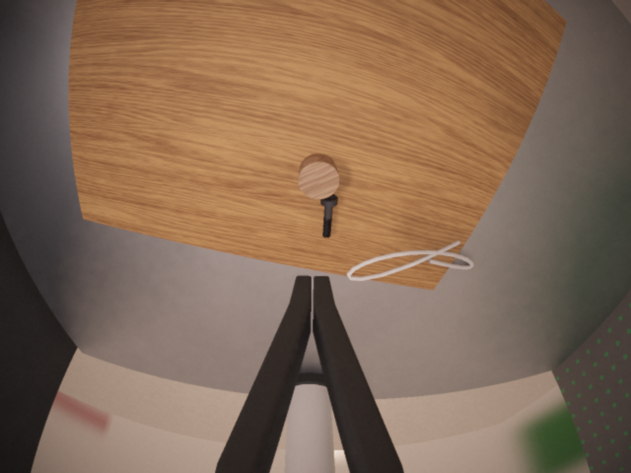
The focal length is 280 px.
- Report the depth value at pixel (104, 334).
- 397 mm
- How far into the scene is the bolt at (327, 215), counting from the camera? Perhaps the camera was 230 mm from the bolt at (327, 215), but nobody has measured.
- 246 mm
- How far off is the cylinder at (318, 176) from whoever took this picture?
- 214 mm
